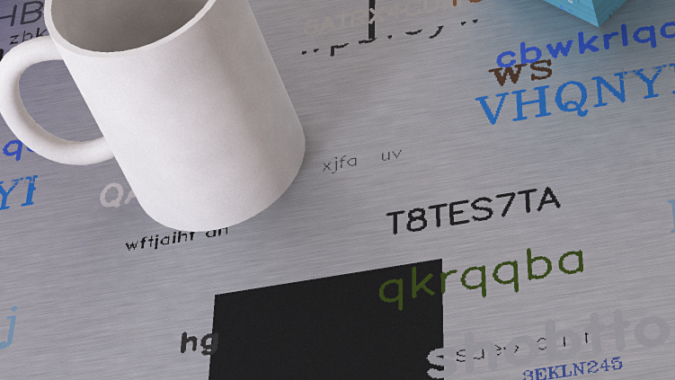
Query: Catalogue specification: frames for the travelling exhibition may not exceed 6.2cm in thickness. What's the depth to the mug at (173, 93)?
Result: 82.5cm.
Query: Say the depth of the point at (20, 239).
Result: 91.2cm.
